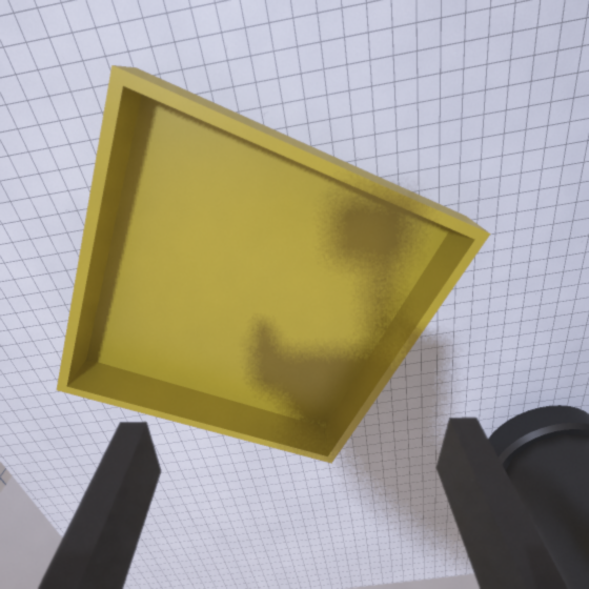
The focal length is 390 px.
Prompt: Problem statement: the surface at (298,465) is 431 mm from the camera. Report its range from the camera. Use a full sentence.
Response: The distance between the lens and the surface at (298,465) is 431 mm.

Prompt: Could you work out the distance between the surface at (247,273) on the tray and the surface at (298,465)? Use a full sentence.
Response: The segment joining the surface at (247,273) on the tray and the surface at (298,465) has a length of 243 mm.

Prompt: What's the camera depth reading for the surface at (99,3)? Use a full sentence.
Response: The z-distance from the camera to the surface at (99,3) is 228 mm.

